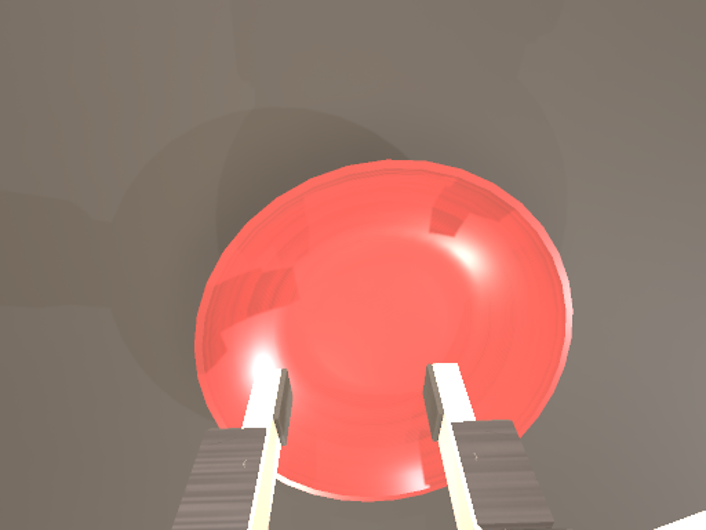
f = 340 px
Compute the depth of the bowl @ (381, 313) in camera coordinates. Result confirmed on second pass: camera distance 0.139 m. 0.139 m
